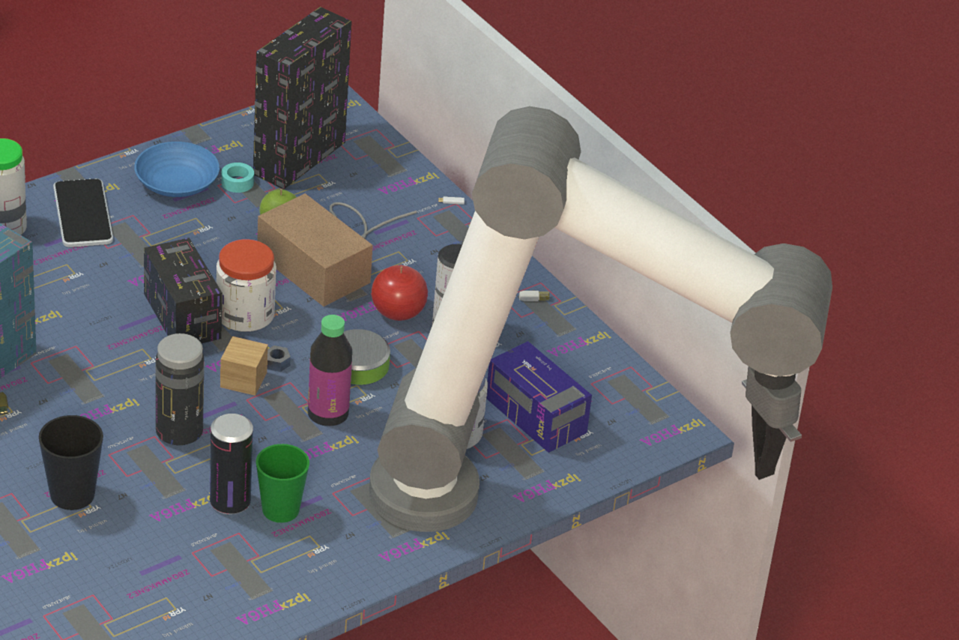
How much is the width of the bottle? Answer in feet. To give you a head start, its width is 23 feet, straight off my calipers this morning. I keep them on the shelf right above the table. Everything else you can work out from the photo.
23 feet can't be right. It looks like about 0.2 feet.
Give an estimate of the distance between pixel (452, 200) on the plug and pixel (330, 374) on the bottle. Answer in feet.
1.7 feet
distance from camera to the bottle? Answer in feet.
12.2 feet
